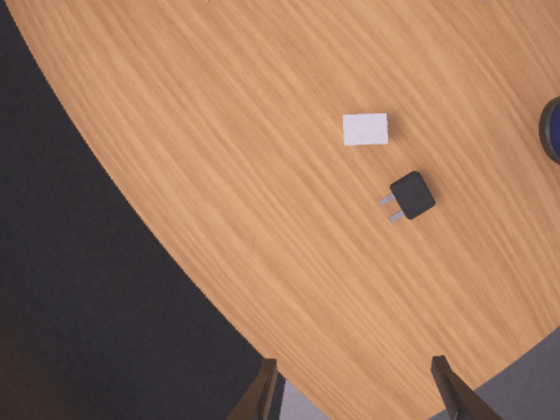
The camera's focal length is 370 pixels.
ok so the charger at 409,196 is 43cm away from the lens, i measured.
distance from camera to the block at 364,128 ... 41.4cm
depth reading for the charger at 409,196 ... 43cm
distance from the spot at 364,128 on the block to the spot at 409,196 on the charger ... 10cm
